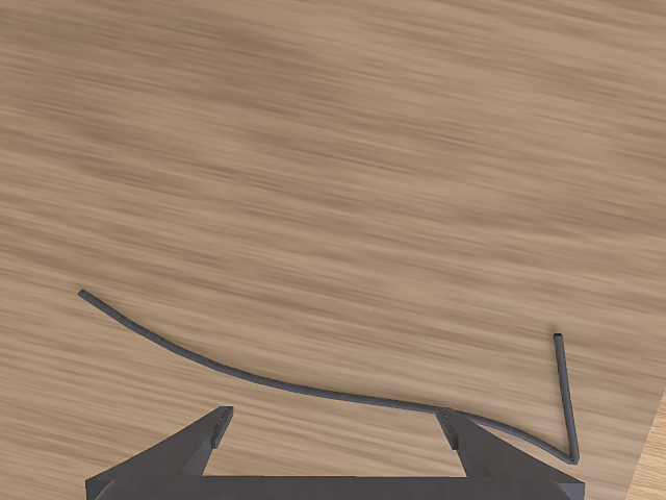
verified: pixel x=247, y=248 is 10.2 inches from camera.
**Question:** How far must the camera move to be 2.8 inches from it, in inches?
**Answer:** 7.4 inches

